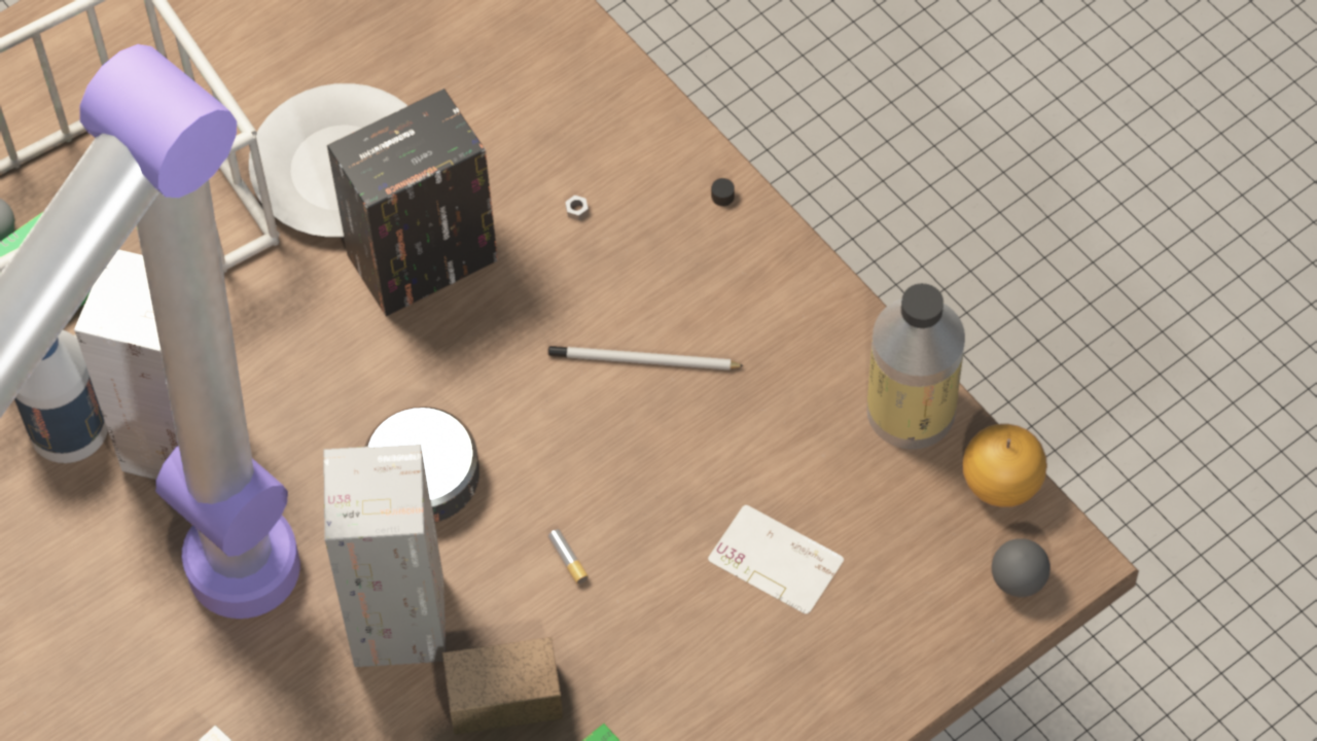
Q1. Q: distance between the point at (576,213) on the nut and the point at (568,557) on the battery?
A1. Approximately 0.3 meters

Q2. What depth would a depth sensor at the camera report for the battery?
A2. Approximately 2.41 meters

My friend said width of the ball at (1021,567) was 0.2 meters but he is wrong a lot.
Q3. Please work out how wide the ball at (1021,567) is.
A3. Approximately 0.04 meters

